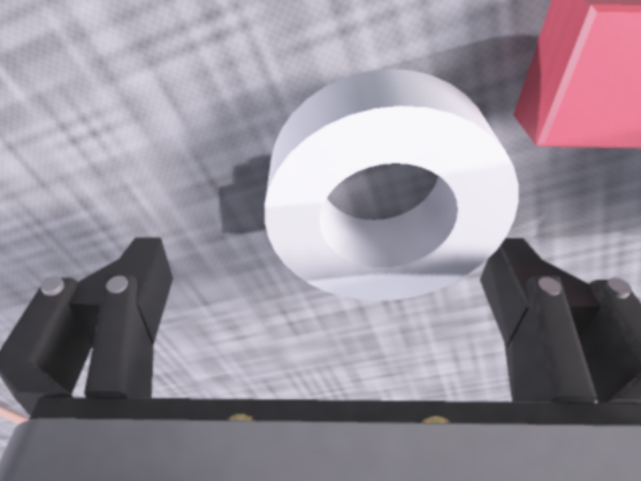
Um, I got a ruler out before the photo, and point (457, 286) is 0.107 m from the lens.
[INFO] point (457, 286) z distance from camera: 0.107 m.
